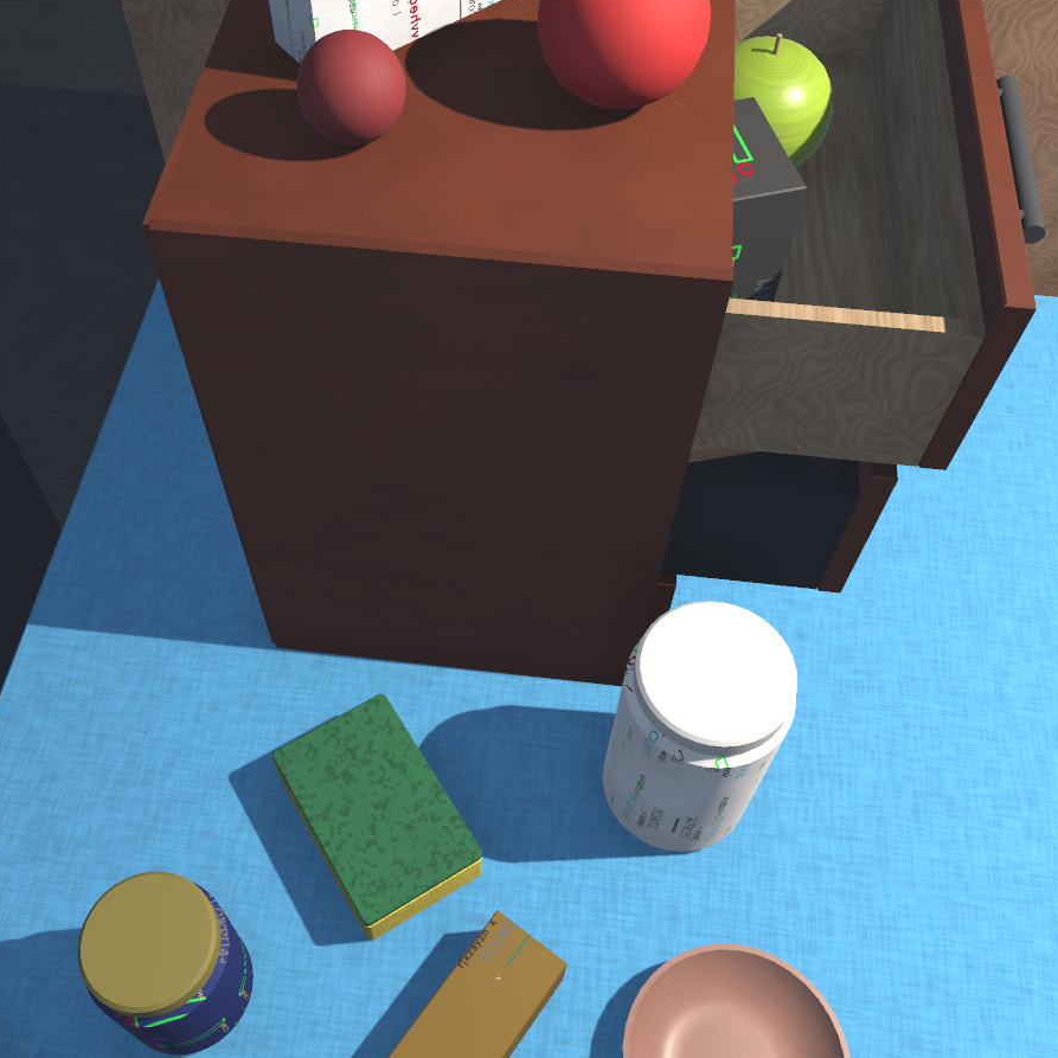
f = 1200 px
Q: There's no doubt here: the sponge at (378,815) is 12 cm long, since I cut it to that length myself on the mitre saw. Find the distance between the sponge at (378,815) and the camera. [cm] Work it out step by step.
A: Real size = 12.0 cm, as given
Endpoints: (329, 720), (430, 904)
Size in the image = √((430 - 329)² + (904 - 720)²) = 210 px
Depth = focal length × real size / size in the image = 1200 × 12.0 / 210 = 68.6 cm
